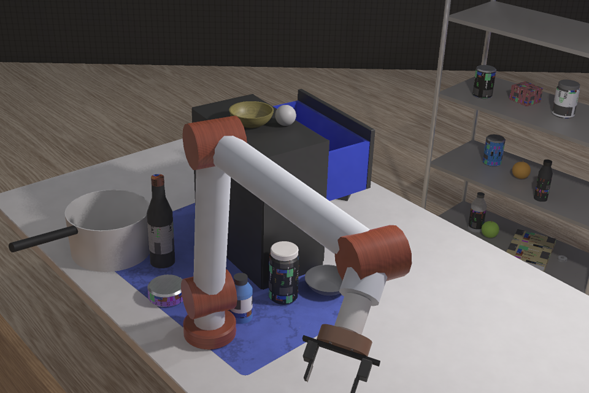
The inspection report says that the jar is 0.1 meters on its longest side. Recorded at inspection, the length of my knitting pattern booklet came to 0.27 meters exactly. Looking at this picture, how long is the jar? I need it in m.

0.1 meters

